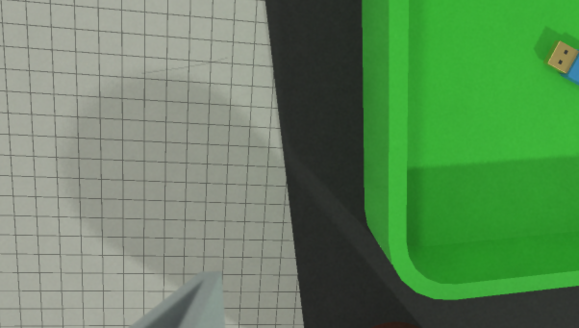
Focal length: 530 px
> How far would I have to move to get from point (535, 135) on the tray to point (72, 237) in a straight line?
235 millimeters
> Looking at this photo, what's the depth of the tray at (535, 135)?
265 millimeters
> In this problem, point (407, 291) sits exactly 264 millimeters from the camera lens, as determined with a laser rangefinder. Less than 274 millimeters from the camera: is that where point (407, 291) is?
yes
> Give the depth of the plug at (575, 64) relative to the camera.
231 millimeters
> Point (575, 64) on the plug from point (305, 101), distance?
122 millimeters
